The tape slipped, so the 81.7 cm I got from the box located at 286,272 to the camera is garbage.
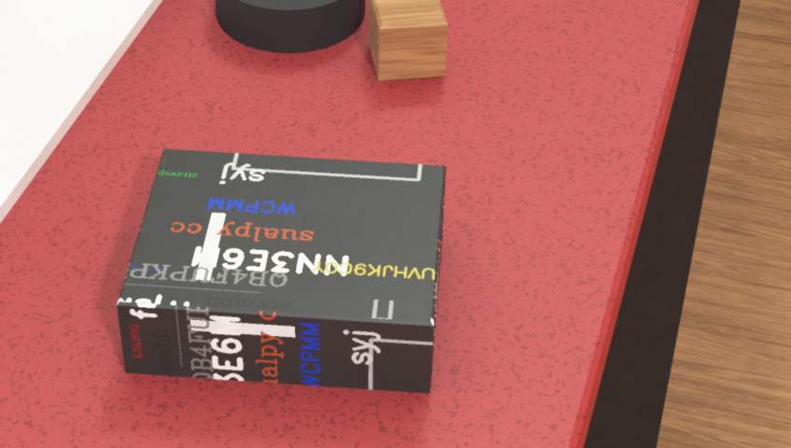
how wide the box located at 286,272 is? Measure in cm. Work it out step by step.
Distance ≈ 46.1 cm
Endpoints: (131, 259), (438, 279)
Size in the image = √((438 - 131)² + (279 - 259)²) = 308 px
Focal length ≈ 1600 px
Real size = distance · size in the image / focal length = 46.1 · 308 / 1600 = 8.9 cm
